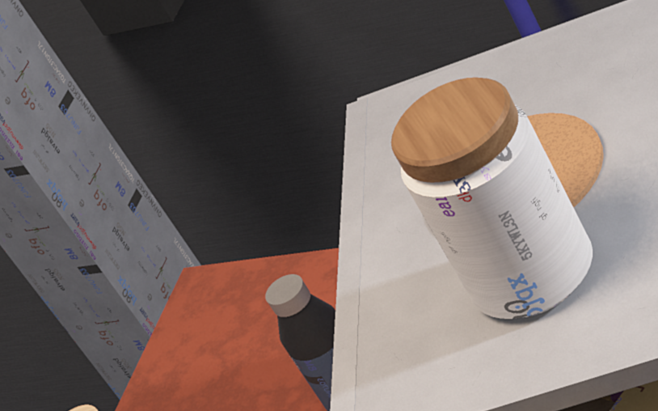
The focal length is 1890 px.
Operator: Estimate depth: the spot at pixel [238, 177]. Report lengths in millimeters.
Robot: Measured from the camera, the spot at pixel [238, 177] is 2981 millimetres away.
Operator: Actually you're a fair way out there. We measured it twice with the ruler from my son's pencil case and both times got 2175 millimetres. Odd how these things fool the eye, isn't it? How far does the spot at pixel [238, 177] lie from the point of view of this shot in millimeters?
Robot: The z-distance from the camera to the spot at pixel [238, 177] is 2175 millimetres.
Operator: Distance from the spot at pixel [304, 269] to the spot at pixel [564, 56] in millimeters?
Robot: The direct distance between the spot at pixel [564, 56] and the spot at pixel [304, 269] works out to 375 millimetres.
